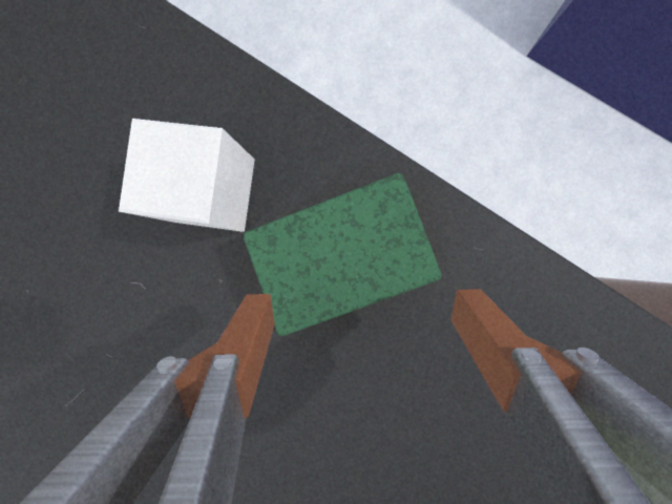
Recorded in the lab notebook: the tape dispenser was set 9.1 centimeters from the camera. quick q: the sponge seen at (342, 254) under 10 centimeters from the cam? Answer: no
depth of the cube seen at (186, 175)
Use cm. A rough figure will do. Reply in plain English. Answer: The camera sees the cube seen at (186, 175) at a depth of 13 centimeters.
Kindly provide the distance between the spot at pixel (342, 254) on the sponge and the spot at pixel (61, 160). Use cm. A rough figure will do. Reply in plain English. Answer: The straight-line distance between the spot at pixel (342, 254) on the sponge and the spot at pixel (61, 160) is 19 centimeters.
